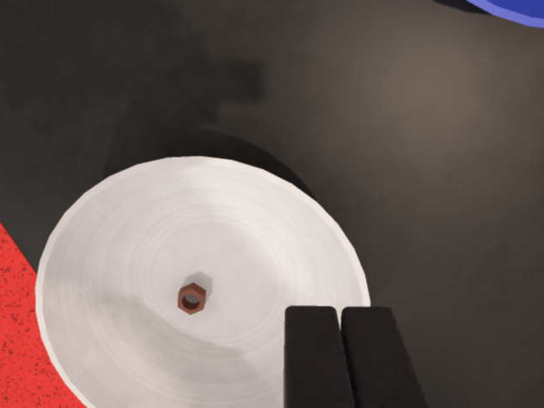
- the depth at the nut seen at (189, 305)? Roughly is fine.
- 11 in
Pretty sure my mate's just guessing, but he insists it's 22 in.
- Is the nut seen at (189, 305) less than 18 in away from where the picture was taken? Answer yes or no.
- yes
